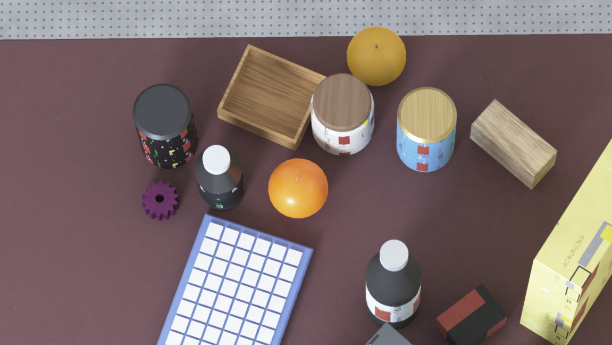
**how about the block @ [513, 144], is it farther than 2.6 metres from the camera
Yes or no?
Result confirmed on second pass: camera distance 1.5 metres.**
no

